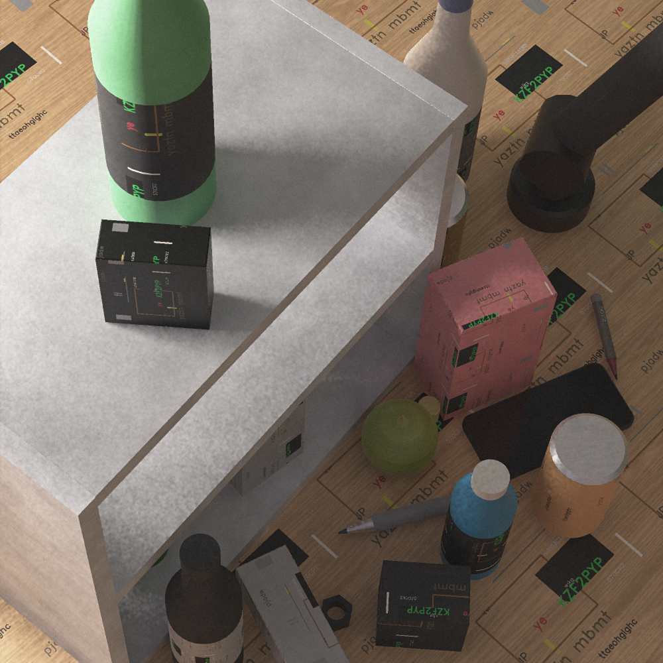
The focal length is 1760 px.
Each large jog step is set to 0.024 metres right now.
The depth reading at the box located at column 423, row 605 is 1.44 metres.
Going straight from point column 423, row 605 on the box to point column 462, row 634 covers 0.04 metres.
